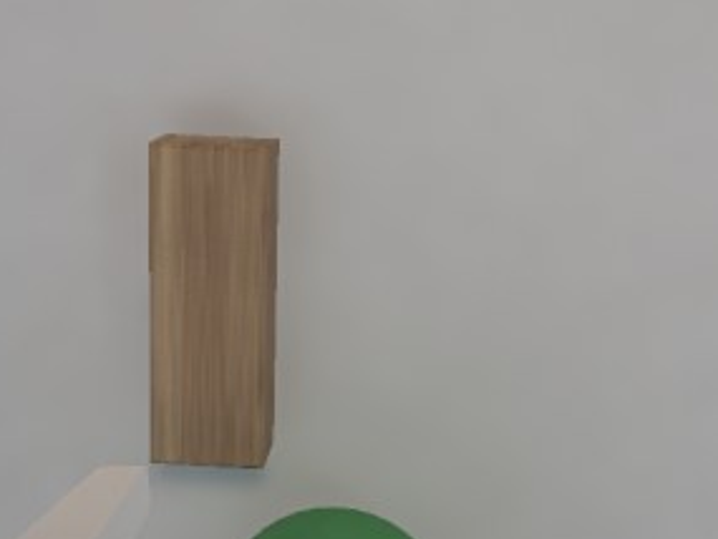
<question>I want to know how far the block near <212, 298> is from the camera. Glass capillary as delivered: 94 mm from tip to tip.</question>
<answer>245 mm</answer>
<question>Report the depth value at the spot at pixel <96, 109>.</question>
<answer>254 mm</answer>
